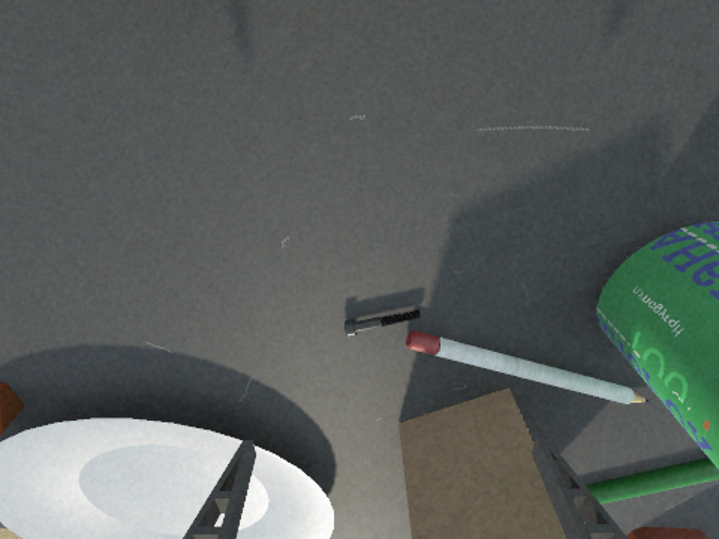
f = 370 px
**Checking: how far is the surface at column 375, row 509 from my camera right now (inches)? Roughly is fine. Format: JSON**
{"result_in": 11}

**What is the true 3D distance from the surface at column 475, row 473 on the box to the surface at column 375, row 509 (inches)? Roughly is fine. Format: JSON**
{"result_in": 5}

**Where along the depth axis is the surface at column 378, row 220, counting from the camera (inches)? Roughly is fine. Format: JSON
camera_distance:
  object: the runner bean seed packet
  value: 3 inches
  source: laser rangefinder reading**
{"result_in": 6}

